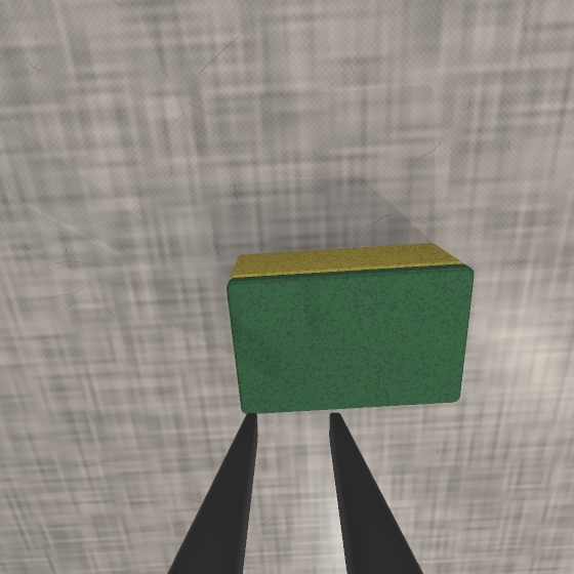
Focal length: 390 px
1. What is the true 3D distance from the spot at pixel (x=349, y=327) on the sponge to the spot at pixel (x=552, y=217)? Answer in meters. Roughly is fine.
0.1 meters
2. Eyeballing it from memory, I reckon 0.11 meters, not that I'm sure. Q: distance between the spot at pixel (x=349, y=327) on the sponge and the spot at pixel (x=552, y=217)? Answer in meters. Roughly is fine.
0.1 meters
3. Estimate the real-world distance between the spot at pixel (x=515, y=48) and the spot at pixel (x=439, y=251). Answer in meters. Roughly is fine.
0.08 meters
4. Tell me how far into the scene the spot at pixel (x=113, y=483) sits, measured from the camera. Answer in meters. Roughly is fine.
0.21 meters
